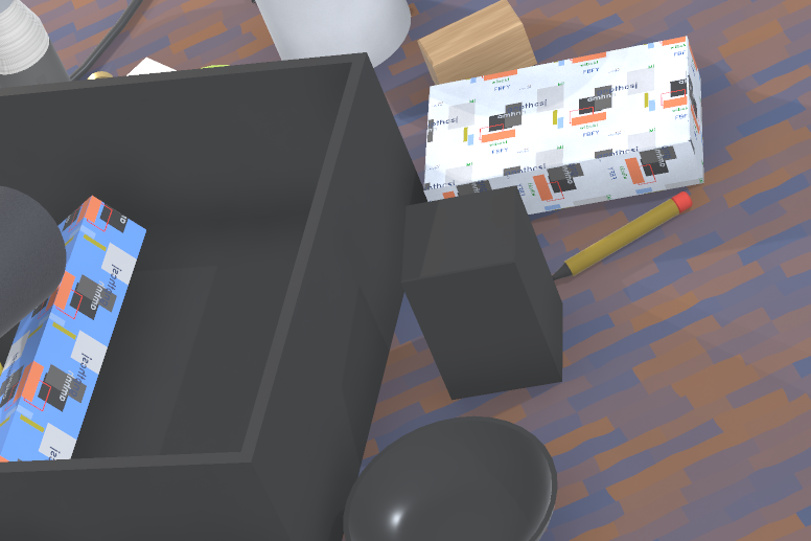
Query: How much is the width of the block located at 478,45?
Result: 0.04 metres.
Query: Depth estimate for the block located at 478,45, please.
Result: 1.86 metres.
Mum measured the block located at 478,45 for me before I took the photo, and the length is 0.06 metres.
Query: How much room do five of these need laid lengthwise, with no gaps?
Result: 0.3 metres.
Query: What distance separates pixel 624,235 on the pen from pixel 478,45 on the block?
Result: 0.17 metres.
